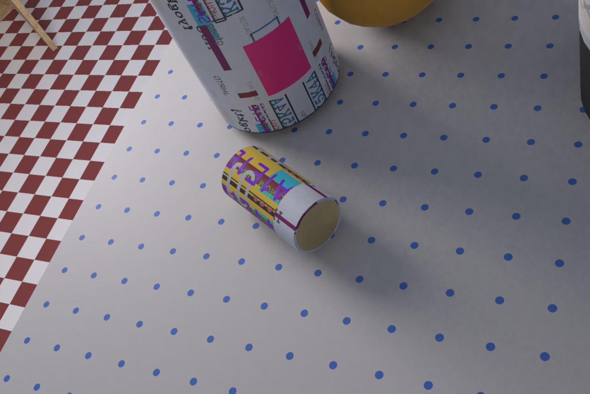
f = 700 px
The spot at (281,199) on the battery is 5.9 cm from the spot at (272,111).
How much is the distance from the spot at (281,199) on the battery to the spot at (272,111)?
5.9 cm

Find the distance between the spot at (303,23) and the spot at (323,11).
~8.2 cm

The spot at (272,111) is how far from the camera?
~32.8 cm

